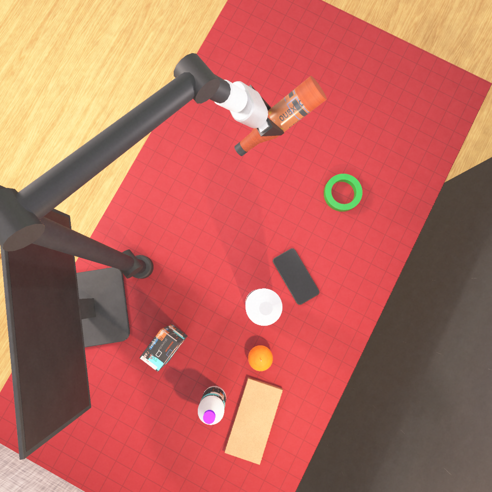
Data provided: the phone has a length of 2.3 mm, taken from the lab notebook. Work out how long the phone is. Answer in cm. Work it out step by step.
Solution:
2.3 mm can't be right, so I'll go by the picture.
Distance: about 117.5 cm
Edges: (282, 253), (309, 299)
Span in the image = sqrt((309 - 282)^2 + (299 - 253)^2) = 53 px
Focal length: about 390 px
Real span = distance * span in the image / focal length = 117.5 * 53 / 390 = 16.0 cm
